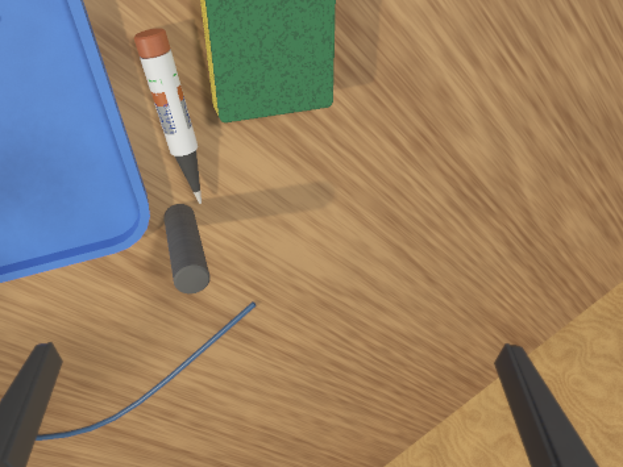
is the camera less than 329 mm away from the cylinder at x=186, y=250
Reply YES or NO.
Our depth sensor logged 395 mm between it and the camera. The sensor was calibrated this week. NO
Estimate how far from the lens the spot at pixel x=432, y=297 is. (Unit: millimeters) ~652 mm
